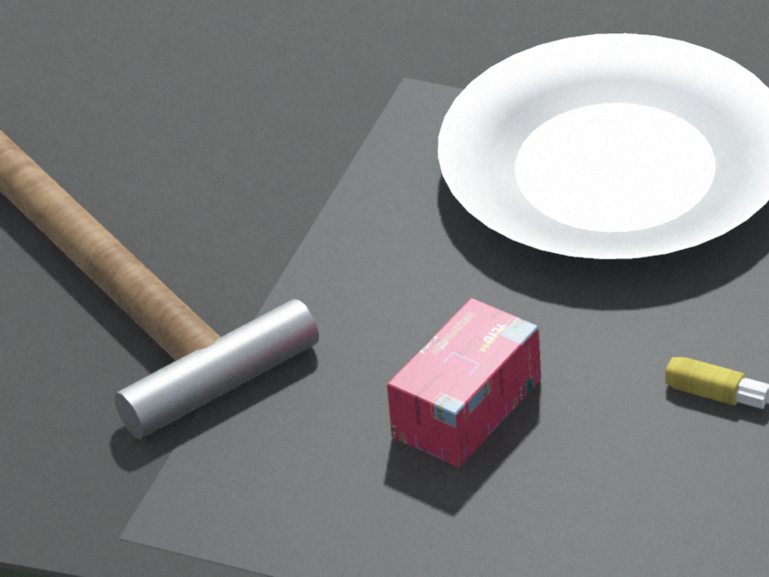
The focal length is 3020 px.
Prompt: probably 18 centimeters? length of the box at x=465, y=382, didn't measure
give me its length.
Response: 9 centimeters.

